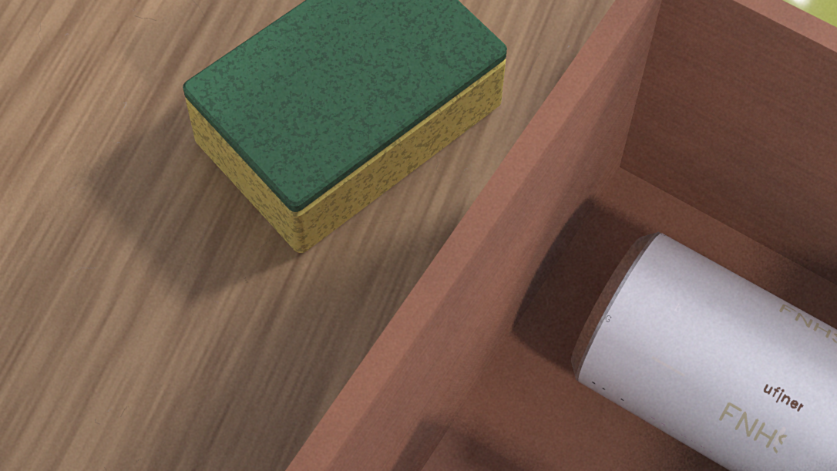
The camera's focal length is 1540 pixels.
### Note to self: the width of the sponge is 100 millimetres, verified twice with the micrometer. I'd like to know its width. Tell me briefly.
100 millimetres

